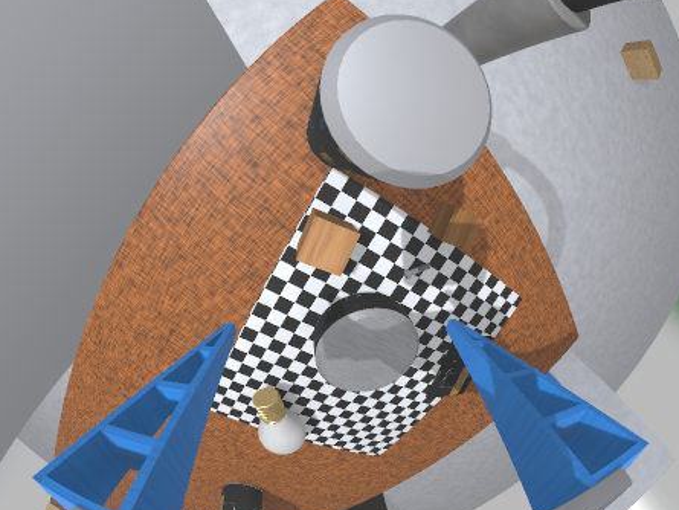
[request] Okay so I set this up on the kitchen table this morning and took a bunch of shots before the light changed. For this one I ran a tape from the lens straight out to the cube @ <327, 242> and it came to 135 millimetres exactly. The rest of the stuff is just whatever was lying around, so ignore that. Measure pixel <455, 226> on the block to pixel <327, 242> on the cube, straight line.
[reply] 69 millimetres
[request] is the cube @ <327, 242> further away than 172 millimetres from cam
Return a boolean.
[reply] false
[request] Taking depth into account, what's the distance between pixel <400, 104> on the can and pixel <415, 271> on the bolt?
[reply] 129 millimetres
